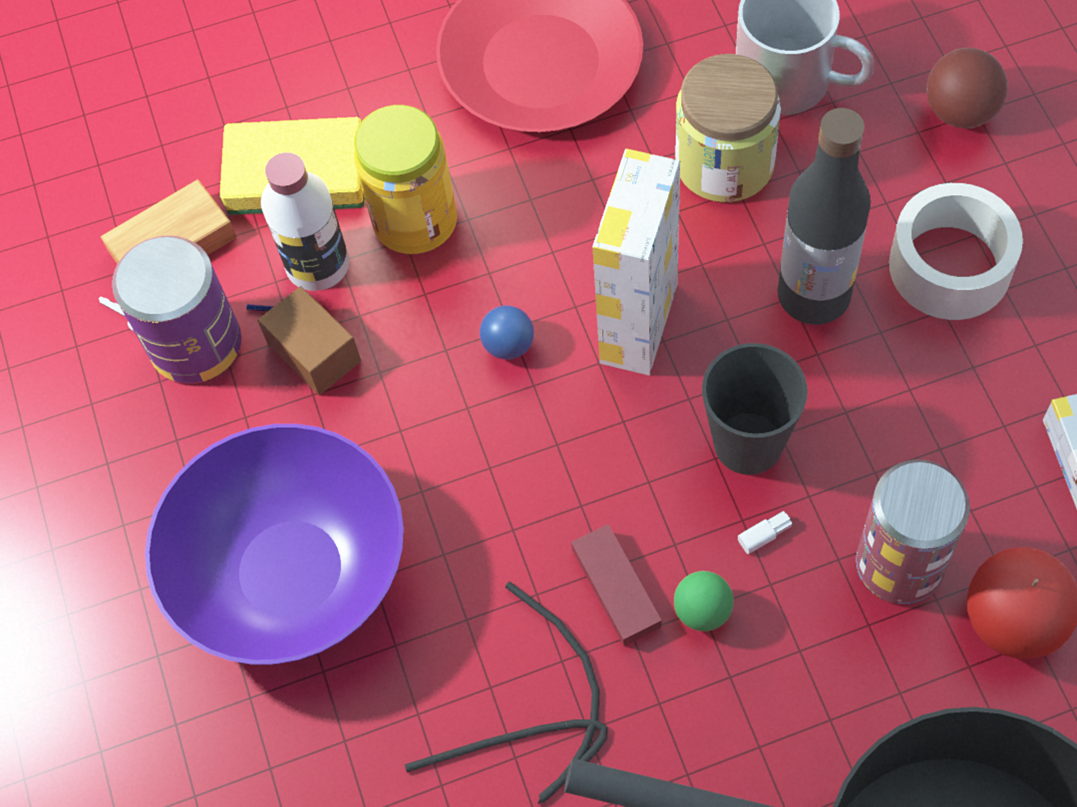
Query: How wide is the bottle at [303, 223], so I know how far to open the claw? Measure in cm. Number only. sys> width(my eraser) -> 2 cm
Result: 5
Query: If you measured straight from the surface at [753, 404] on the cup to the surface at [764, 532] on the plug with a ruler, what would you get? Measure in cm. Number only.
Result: 10
